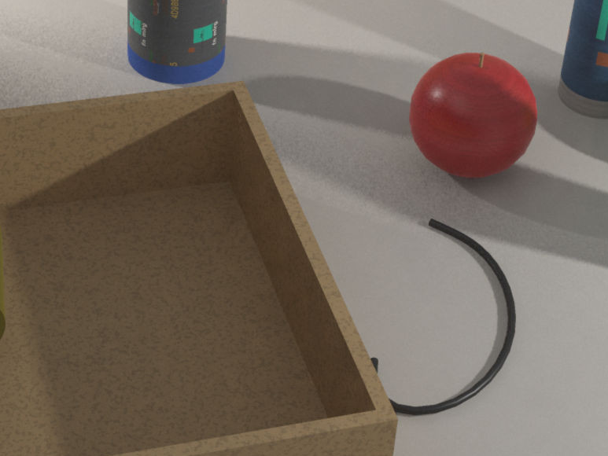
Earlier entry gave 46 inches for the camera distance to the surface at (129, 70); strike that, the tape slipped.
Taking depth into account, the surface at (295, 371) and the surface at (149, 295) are 4 inches apart.
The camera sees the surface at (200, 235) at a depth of 43 inches.
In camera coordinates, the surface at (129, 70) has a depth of 49 inches.
